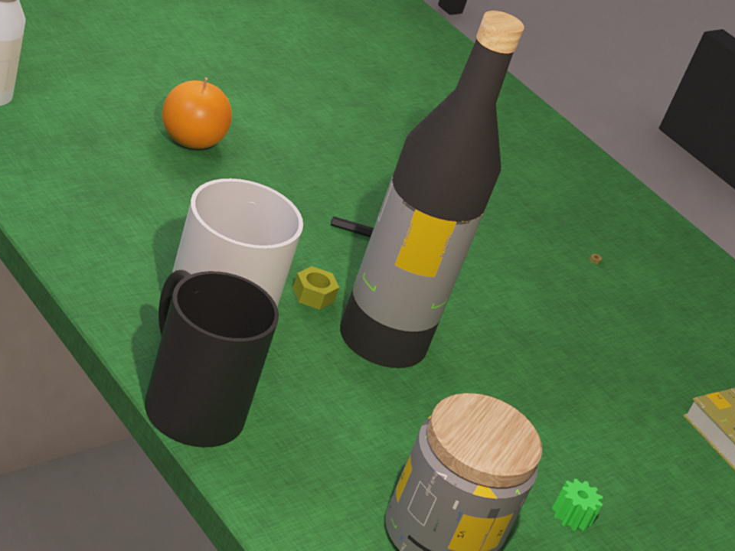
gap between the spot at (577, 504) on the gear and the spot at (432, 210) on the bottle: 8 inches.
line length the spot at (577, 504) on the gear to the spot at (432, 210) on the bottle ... 8 inches
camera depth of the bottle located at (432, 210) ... 36 inches
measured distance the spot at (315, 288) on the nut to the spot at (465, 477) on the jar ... 10 inches
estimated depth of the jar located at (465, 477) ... 32 inches
